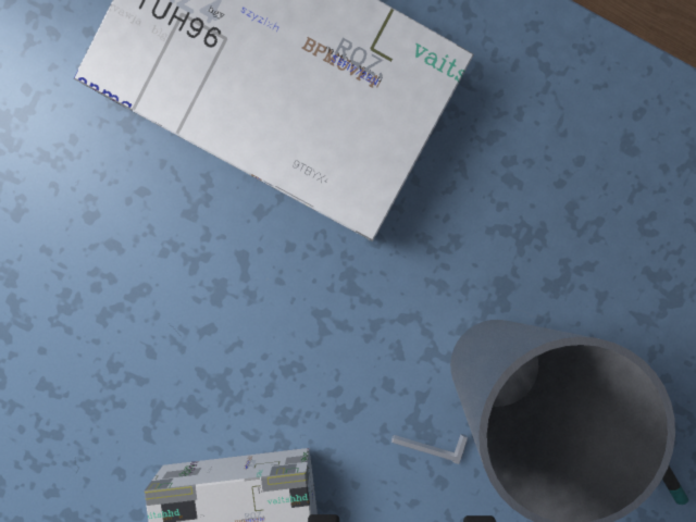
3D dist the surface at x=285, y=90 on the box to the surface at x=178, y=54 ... 5.5 cm.
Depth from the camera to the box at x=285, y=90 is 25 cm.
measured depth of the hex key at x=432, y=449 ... 29.1 cm.
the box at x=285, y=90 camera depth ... 25 cm.
